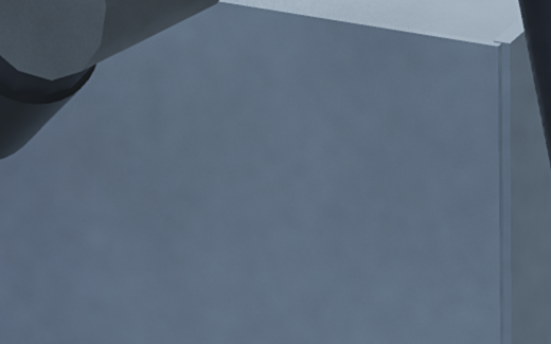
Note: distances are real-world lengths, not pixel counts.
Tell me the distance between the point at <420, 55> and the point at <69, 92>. roughly 6.9 inches
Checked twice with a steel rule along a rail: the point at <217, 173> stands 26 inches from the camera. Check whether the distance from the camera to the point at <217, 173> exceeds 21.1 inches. yes
